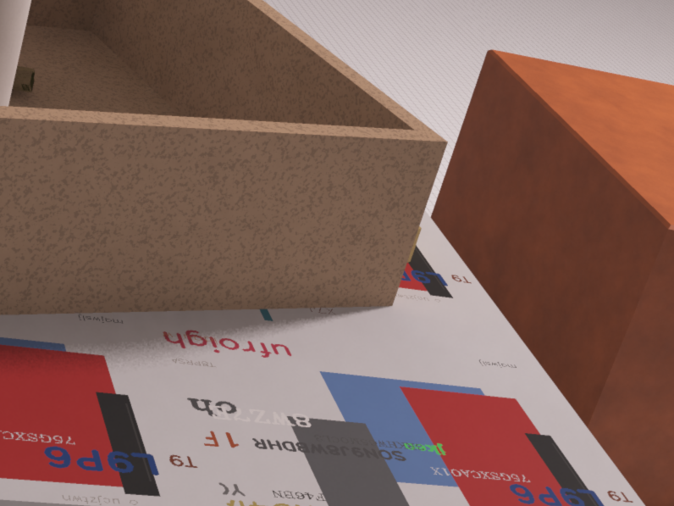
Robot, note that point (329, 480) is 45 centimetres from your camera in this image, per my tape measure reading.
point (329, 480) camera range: 45 centimetres
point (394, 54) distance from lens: 292 centimetres
